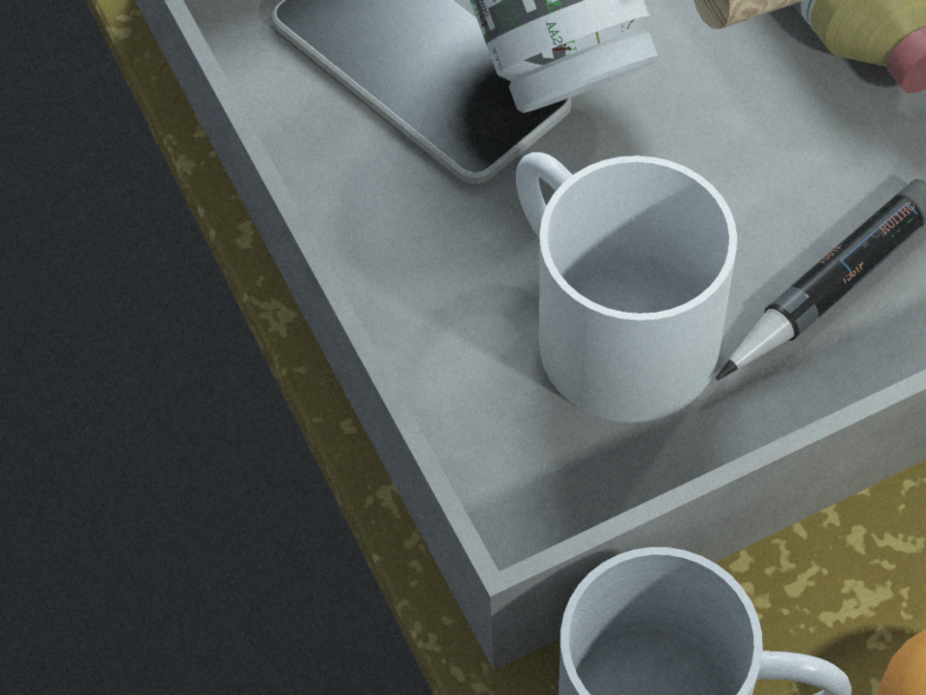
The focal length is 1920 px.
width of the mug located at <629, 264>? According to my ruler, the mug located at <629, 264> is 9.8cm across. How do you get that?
True size: about 9.8 cm (from the question)
So the width is 9.8 cm.
